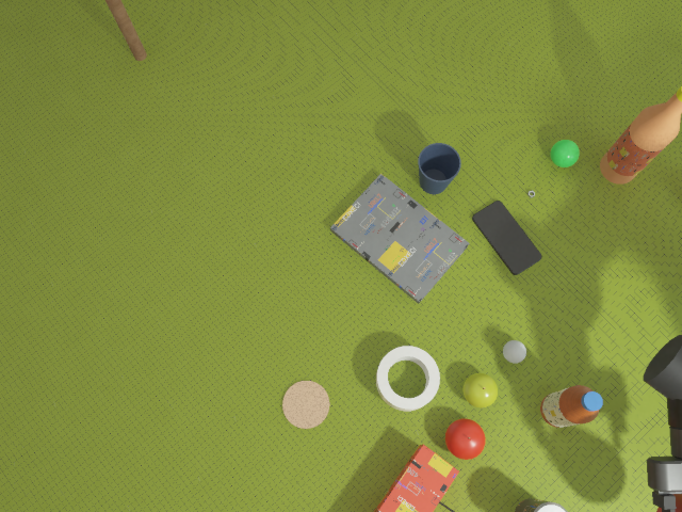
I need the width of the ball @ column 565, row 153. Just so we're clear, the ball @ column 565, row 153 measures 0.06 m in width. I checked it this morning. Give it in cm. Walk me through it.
Actual size = 6.0 cm, as given
There's nothing to calculate: the width is 6.0 cm.
